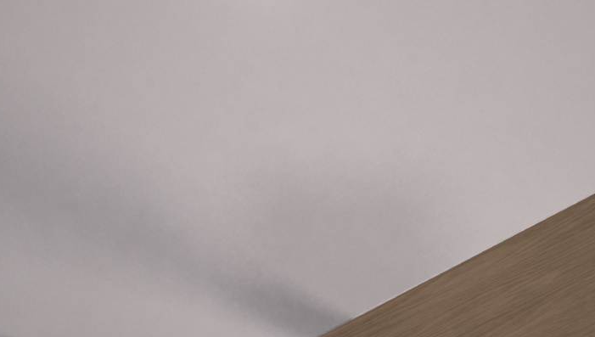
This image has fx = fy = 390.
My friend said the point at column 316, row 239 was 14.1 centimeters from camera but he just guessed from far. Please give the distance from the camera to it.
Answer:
I'd estimate 11.7 centimeters.
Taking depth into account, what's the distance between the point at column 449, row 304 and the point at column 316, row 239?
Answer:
About 98.7 centimeters apart.
